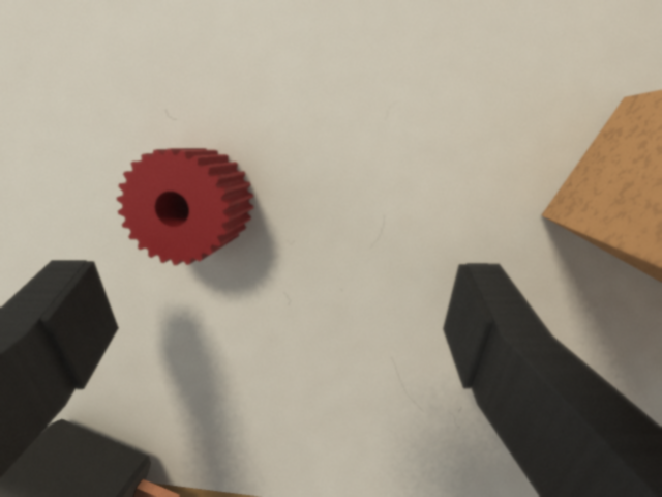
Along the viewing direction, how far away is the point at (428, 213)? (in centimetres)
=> Roughly 12.2 centimeters
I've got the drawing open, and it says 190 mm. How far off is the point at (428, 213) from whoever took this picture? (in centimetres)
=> 19 centimeters
